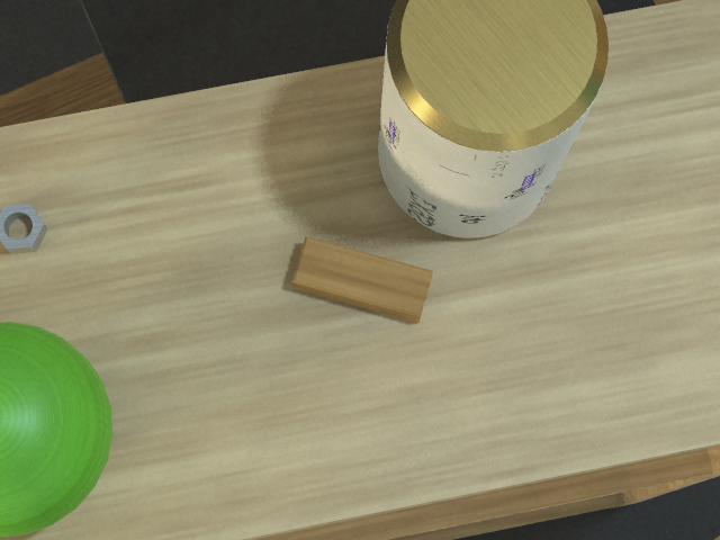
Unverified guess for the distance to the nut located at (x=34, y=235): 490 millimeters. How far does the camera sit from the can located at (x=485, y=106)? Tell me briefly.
Approximately 459 millimeters.
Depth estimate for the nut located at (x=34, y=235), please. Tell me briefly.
Somewhere near 566 millimeters.
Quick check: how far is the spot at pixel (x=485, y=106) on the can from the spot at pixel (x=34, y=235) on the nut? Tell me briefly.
Just about 190 millimeters.
